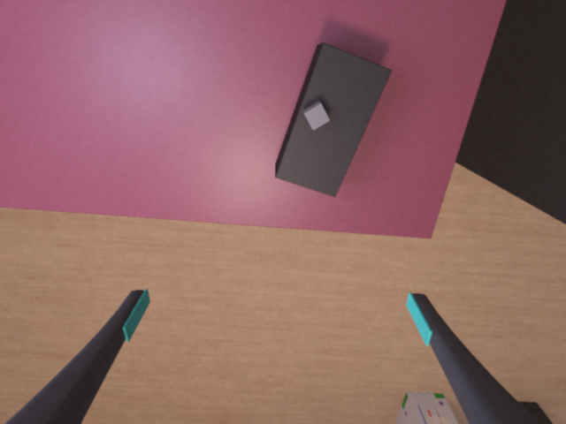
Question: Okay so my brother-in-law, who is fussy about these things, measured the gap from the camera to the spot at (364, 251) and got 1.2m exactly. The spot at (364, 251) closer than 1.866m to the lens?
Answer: yes

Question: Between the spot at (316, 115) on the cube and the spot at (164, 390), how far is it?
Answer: 1.601m

